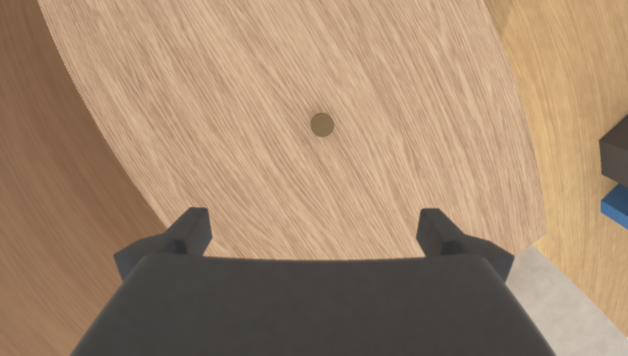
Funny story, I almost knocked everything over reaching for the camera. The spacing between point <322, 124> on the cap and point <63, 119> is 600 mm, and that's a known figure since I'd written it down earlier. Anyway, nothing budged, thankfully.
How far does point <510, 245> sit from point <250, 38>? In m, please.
0.533 m
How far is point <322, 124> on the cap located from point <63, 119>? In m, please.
0.6 m
